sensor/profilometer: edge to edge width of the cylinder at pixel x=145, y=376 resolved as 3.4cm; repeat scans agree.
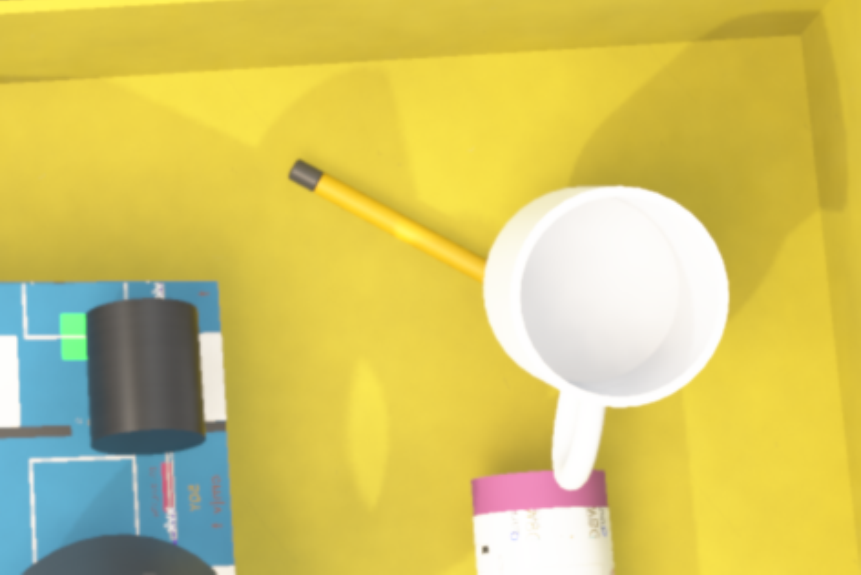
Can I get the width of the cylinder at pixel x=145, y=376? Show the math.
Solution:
True size: about 3.4 cm (given)
There's nothing to calculate: the width is 3.4 cm.
